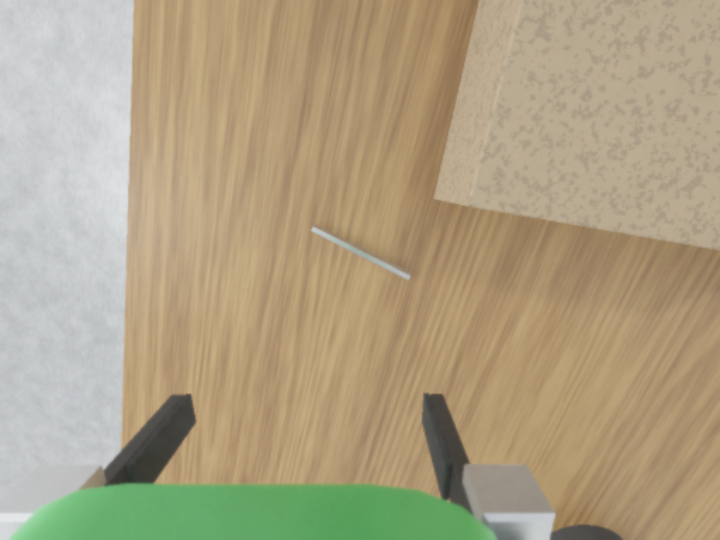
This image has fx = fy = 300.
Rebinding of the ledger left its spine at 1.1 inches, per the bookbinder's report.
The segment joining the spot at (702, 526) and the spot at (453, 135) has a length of 16 inches.
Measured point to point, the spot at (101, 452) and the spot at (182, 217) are 60.7 inches apart.
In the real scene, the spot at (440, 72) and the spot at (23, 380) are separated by 67 inches, point to point.
